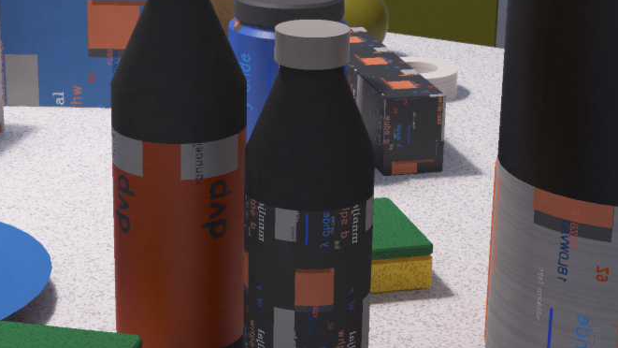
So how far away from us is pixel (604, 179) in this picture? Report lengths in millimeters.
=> 473
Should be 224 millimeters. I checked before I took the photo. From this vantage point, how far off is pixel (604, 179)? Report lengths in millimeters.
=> 224
